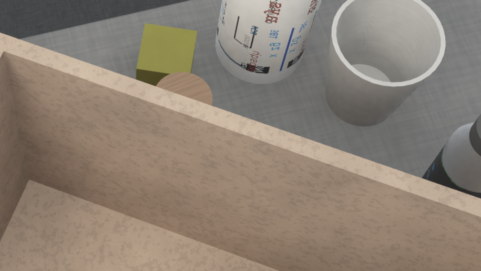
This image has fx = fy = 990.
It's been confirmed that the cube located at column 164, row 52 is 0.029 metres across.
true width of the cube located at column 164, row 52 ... 0.029 metres.
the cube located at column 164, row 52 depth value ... 0.535 metres.
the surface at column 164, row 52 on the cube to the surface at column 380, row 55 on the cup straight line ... 0.123 metres.
